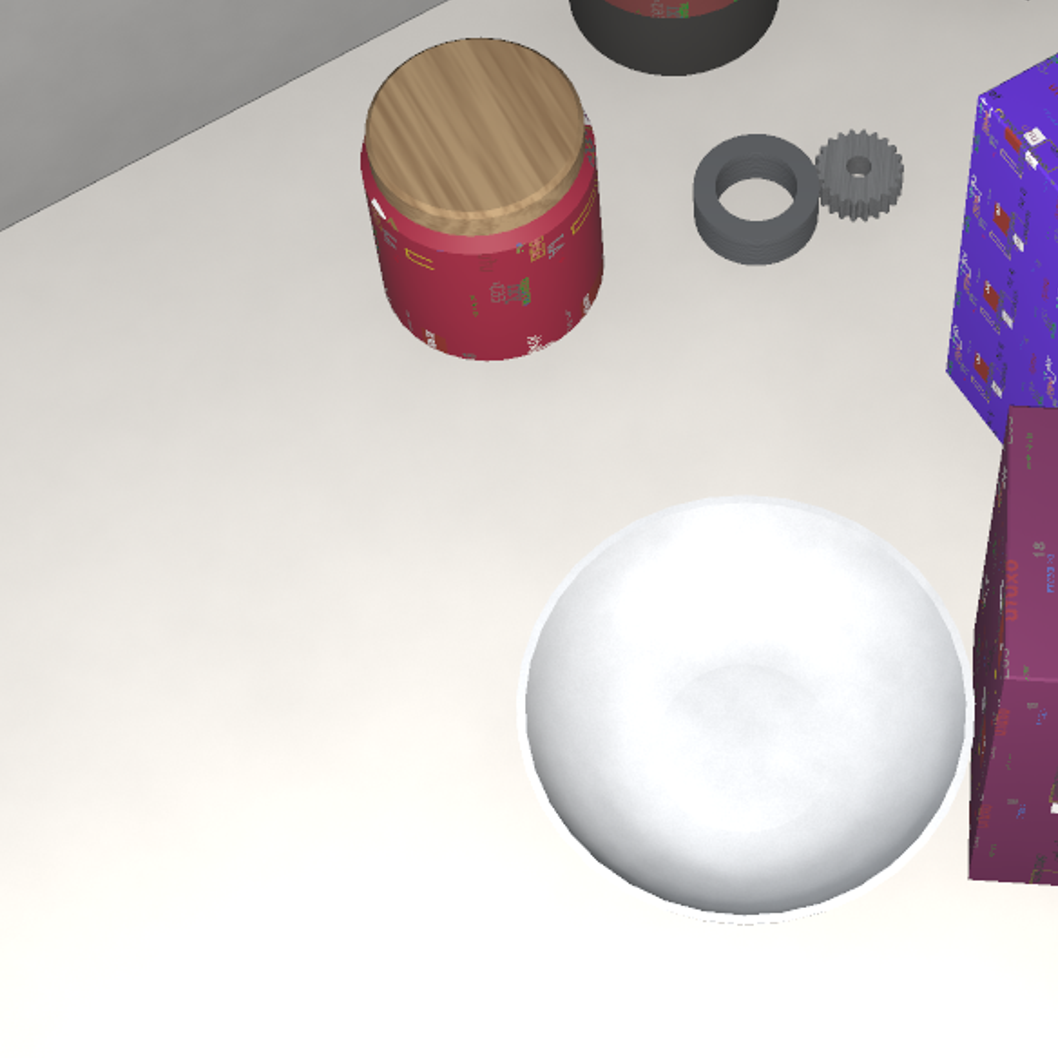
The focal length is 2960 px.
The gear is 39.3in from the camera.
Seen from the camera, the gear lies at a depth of 39.3in.
